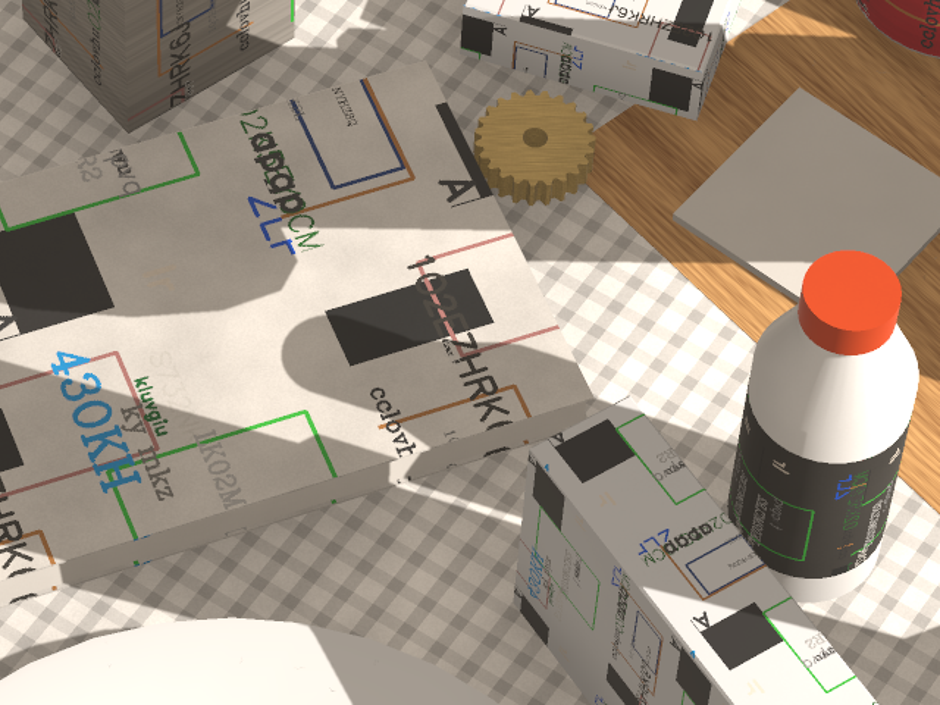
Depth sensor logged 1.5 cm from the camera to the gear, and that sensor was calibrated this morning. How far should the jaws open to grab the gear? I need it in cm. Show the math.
1.5 cm can't be right, so I'll go by the picture.
Depth ≈ 149.5 cm
Edge pixels: (475, 142), (593, 153)
Size in the image = √((593 − 475)² + (153 − 142)²) = 119 px
Focal length ≈ 4330 px
Physical size = depth × size in the image / focal length = 149.5 × 119 / 4330 = 4.1 cm
